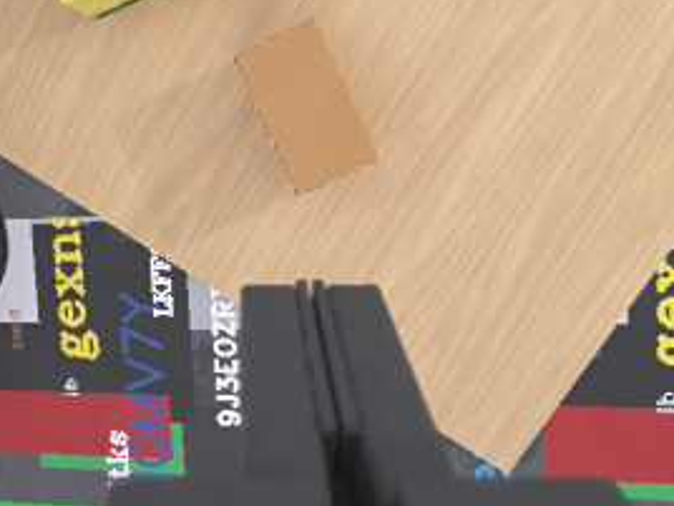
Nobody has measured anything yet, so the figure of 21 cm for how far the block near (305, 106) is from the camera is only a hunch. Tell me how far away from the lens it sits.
25.6 cm.

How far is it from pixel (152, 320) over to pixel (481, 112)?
19.2 cm.

